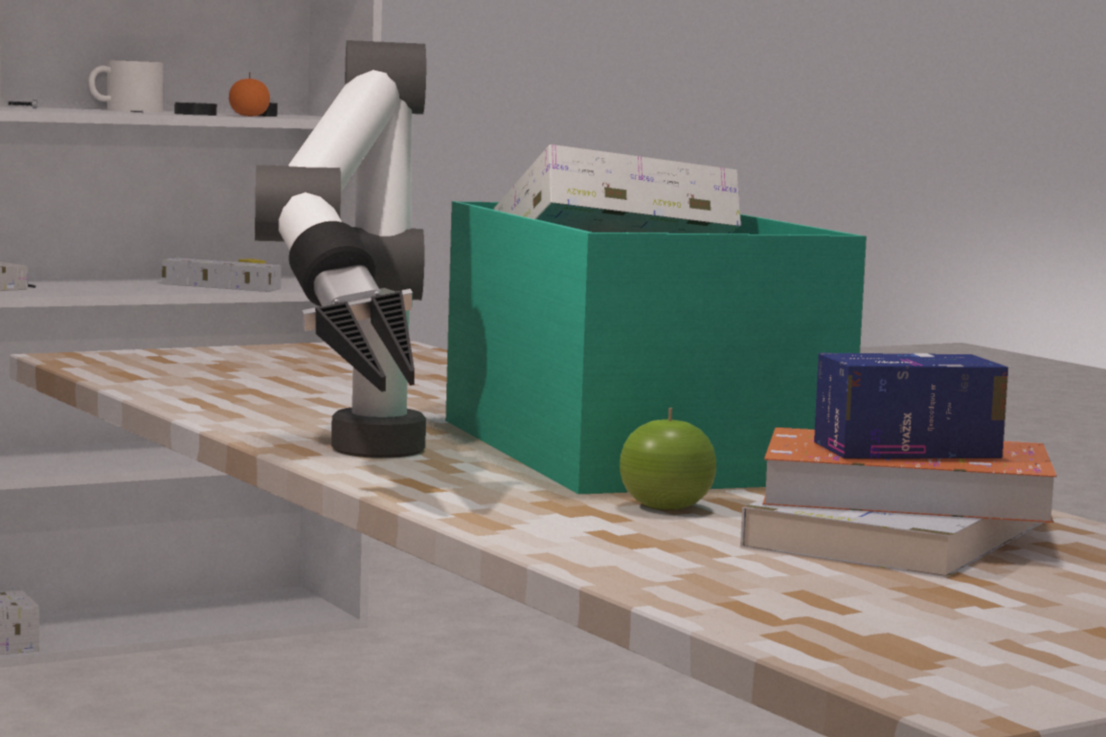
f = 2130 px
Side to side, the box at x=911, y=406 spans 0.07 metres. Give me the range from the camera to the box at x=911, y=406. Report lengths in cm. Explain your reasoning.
Real size: about 7.0 cm, as given
Edge pixels: (911, 354), (911, 457)
Size in pixels = 457 - 354 = 103 px
Depth = focal length * real size / size in pixels = 2130 * 7.0 / 103 = 144.8 cm
